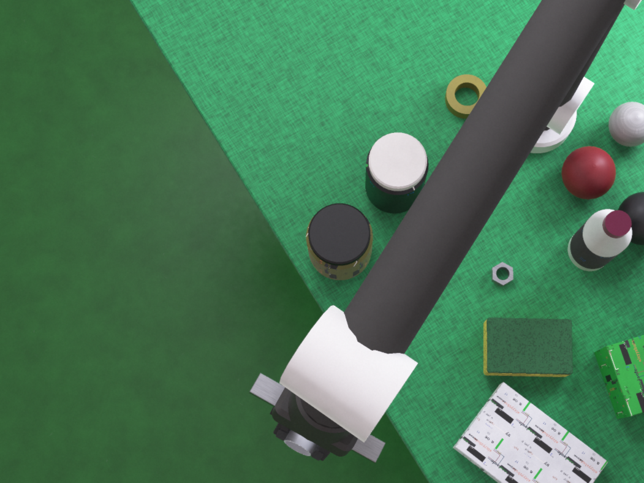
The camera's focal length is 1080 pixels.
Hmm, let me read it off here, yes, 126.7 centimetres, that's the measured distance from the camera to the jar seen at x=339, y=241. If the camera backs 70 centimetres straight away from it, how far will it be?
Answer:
196.7 centimetres
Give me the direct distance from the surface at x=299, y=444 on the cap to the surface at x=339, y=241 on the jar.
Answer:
29.1 centimetres
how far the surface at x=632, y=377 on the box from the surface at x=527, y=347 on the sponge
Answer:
12.6 centimetres
